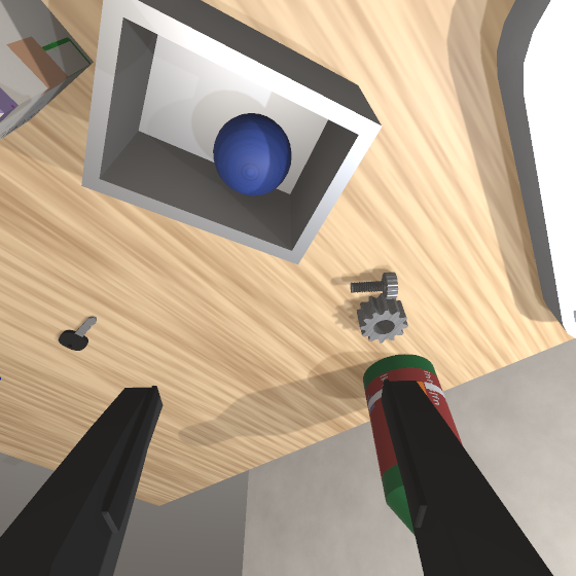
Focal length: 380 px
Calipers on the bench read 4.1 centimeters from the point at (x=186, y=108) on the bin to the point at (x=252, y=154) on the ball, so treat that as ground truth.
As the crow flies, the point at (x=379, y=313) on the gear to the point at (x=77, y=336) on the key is 18.7 centimeters.
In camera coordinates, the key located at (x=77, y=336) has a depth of 24.1 centimeters.
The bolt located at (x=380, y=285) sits 20.8 centimeters from the camera.
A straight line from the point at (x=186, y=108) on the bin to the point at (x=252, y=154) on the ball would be 4.1 centimeters long.
